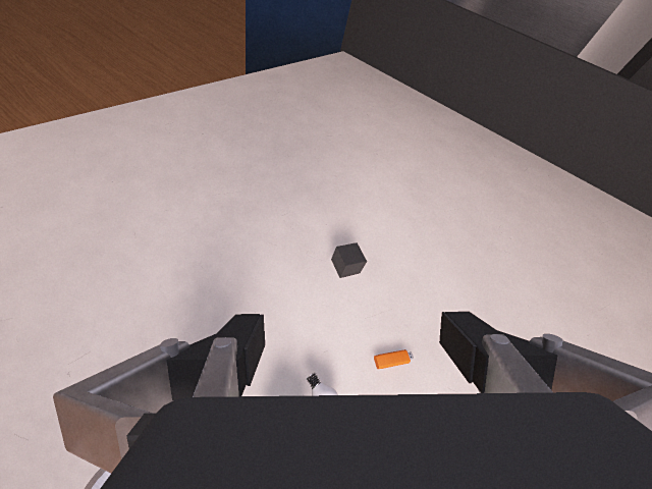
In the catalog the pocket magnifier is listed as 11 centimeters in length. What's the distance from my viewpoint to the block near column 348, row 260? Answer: approx. 36.3 centimeters
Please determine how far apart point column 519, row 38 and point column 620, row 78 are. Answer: approx. 22.7 centimeters
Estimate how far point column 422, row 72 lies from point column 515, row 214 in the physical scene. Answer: approx. 51.6 centimeters
